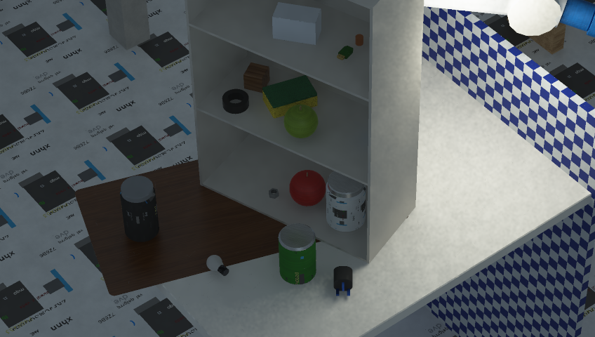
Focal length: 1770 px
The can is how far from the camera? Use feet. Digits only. 11.4
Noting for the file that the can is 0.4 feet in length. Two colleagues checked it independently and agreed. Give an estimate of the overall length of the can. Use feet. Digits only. 0.4
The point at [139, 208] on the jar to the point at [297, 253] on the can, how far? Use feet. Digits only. 1.1
